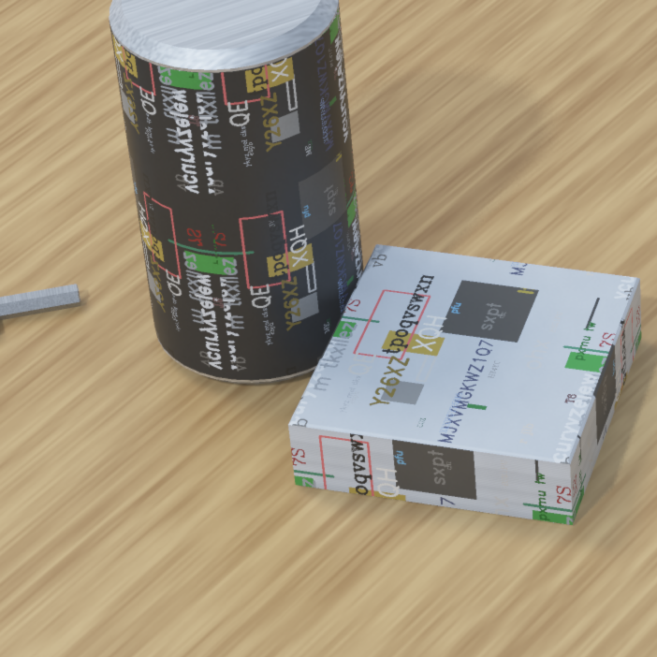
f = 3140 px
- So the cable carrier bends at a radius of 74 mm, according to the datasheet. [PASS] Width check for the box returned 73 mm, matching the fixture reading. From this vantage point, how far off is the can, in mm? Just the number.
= 744
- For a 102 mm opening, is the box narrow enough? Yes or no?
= Yes
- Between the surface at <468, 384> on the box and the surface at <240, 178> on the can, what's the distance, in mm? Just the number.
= 73
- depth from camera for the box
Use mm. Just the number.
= 754
